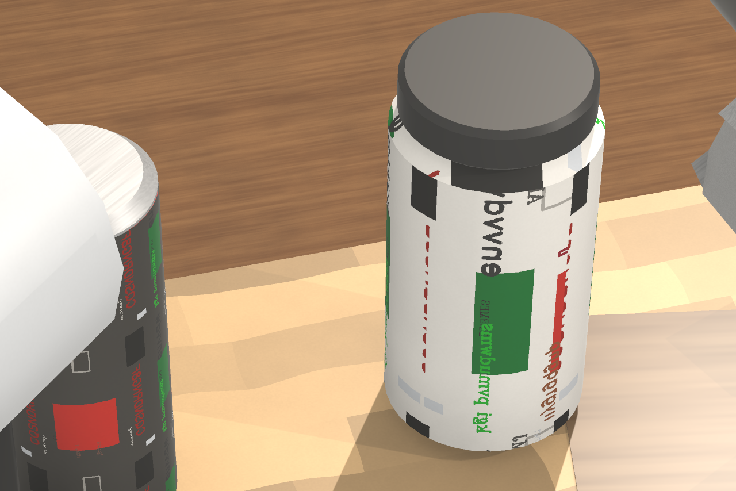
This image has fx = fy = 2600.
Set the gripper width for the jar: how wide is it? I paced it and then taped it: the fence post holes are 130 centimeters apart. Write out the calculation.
Depth ≈ 79.9 cm
Opposite edges: (386, 228), (595, 235)
Apparent size = sqrt((595 - 386)^2 + (235 - 228)^2) = 209 px
Physical size = depth * apparent size / focal length = 79.9 * 209 / 2600 = 6.4 cm
